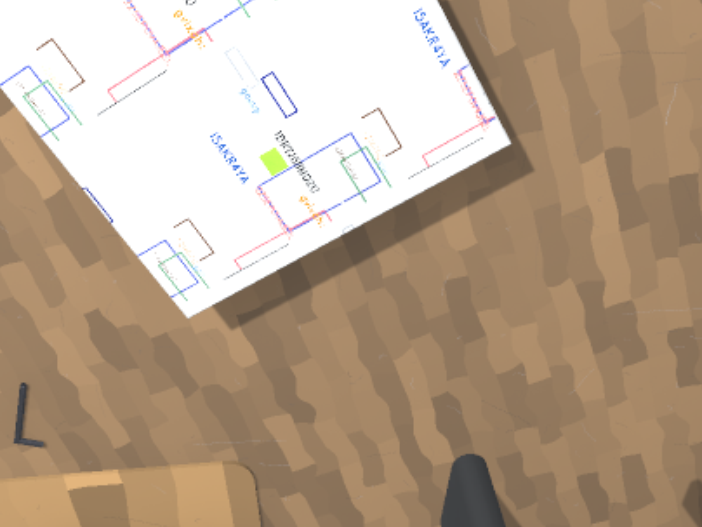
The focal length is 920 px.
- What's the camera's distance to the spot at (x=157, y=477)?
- I'd say 485 mm.
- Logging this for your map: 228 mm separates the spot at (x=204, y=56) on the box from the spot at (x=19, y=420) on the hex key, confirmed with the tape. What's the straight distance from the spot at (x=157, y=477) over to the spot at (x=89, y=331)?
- Straight line: 99 mm.
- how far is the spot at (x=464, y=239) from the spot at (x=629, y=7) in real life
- Straight line: 116 mm.
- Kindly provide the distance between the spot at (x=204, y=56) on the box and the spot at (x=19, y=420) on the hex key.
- That's given as 228 mm.
